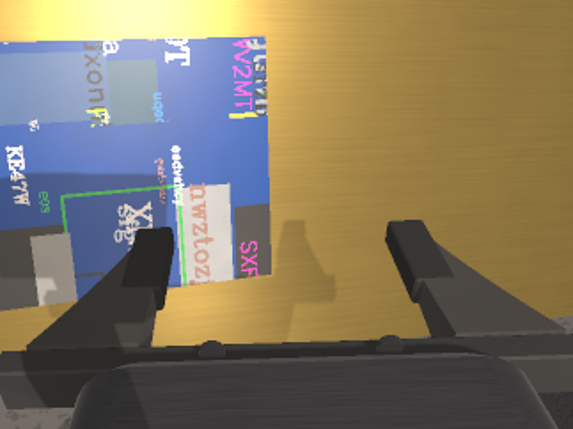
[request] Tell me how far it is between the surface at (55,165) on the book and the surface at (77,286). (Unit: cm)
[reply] 6.1 centimeters.
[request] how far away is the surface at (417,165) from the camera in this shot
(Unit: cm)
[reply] 28.8 centimeters.
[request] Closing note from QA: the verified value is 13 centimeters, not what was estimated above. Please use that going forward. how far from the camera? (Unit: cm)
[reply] 13 centimeters.
